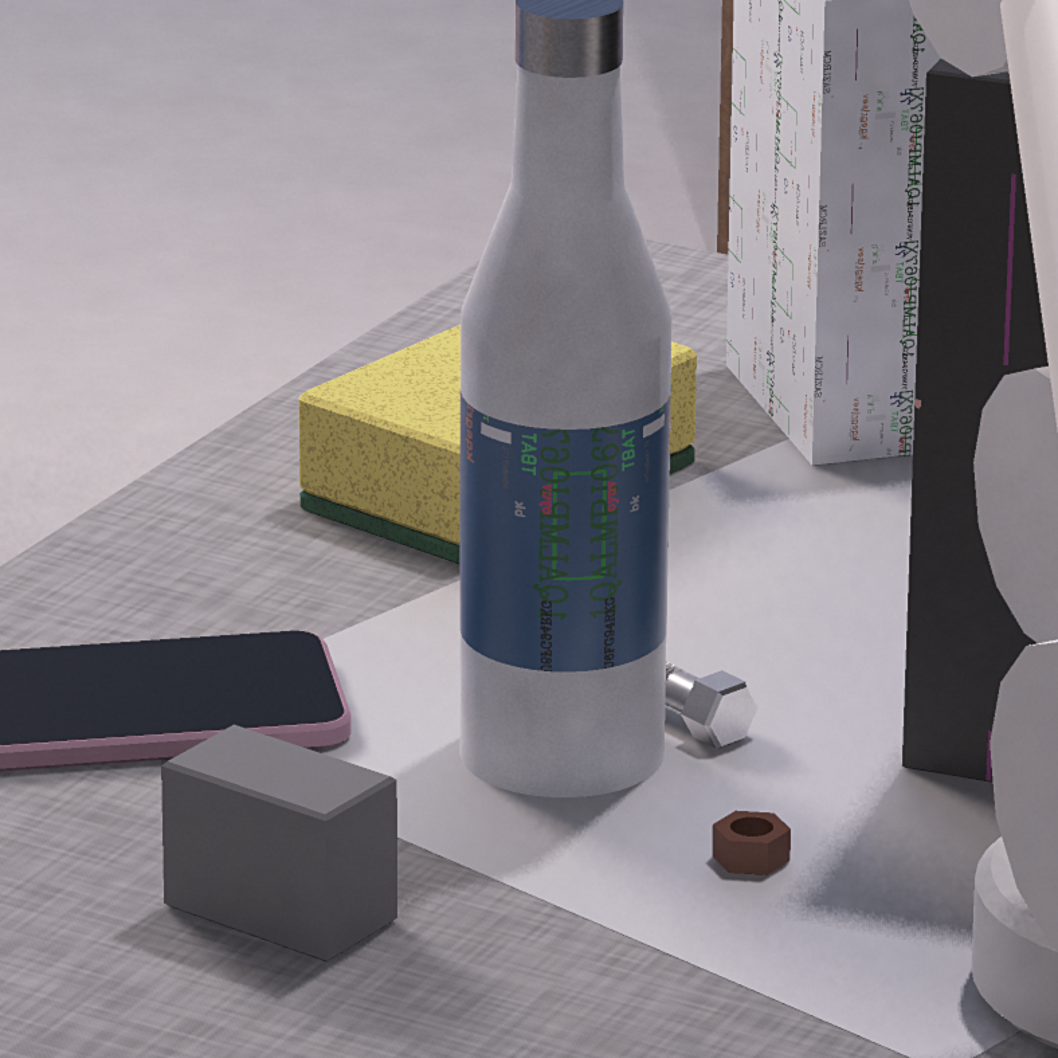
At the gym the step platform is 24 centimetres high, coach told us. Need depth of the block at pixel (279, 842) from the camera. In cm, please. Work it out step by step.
Physical size: about 6.8 cm
Edge pixels: (163, 804), (396, 881)
Size in the image = sqrt((396 - 163)^2 + (881 - 804)^2) = 245 px
Focal length: about 5940 px
Distance from the camera = focal length * physical size / size in the image = 5940 * 6.8 / 245 = 164.9 cm
